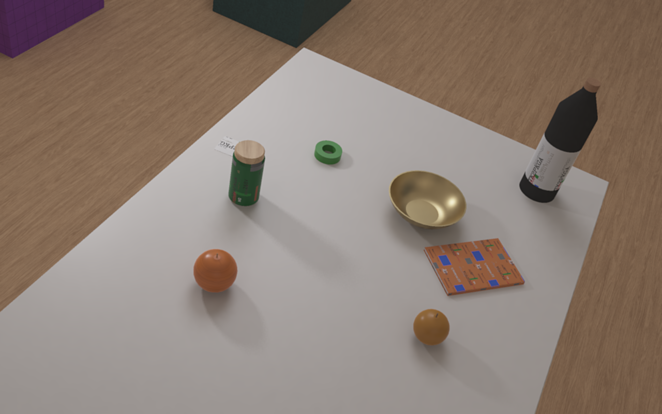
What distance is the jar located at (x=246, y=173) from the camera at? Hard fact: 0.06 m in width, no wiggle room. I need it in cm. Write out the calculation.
Real size = 6.0 cm, as given
Endpoints: (231, 170), (262, 175)
Size in pixels = √((262 - 231)² + (175 - 170)²) = 31 px
Focal length ≈ 720 px
Distance = focal length × real size / size in pixels = 720 × 6.0 / 31 = 139.4 cm
